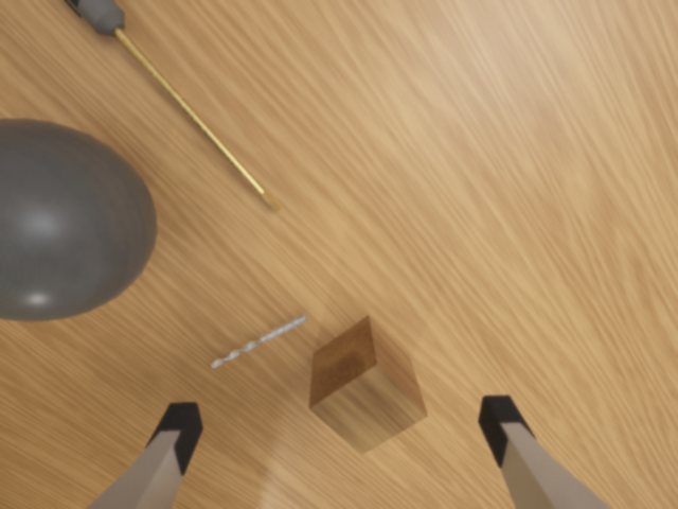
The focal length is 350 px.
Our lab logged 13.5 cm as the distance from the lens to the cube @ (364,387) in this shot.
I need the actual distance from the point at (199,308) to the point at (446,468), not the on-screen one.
~16.8 cm
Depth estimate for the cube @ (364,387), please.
13.5 cm
